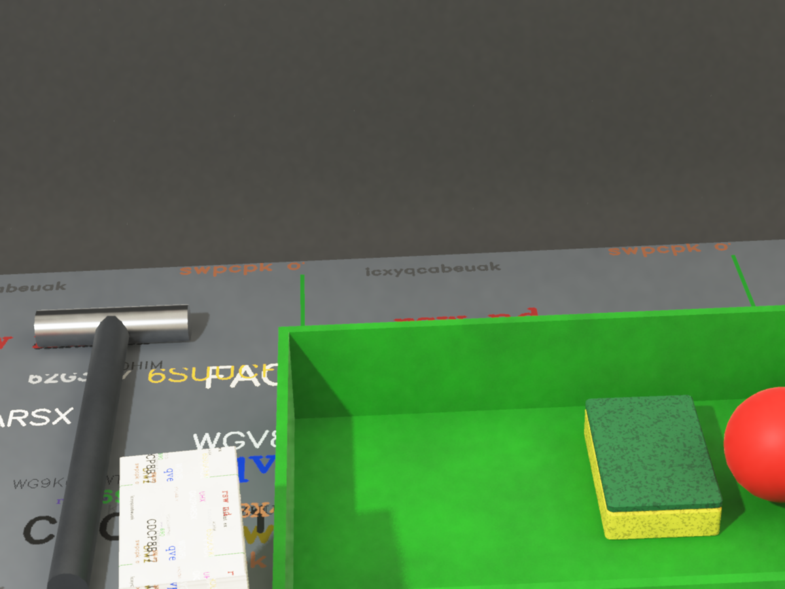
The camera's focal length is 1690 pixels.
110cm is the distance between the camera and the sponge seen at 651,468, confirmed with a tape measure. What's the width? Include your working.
Distance ≈ 110.0 cm (from the question)
Opposite edges: (591, 469), (712, 464)
Apparent size = √((712 - 591)² + (469 - 464)²) = 121 px
Real size = distance × apparent size / focal length = 110.0 × 121 / 1690 = 7.9 cm
